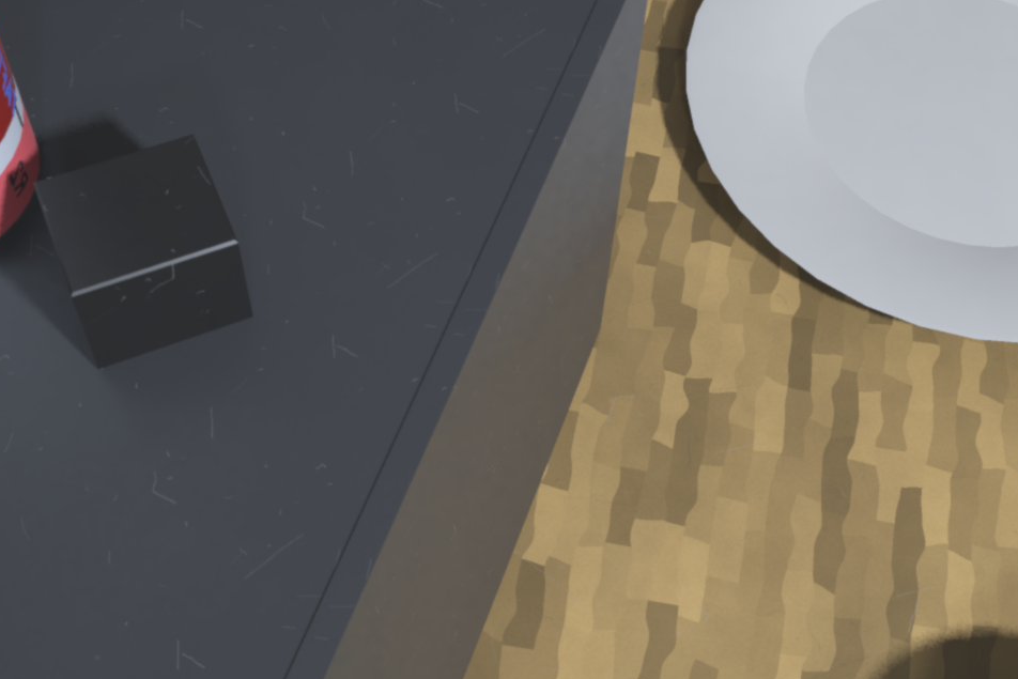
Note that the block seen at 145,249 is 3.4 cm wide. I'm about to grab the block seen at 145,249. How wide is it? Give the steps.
Real size: about 3.4 cm (your figure)
There's nothing to calculate: the width is 3.4 cm.
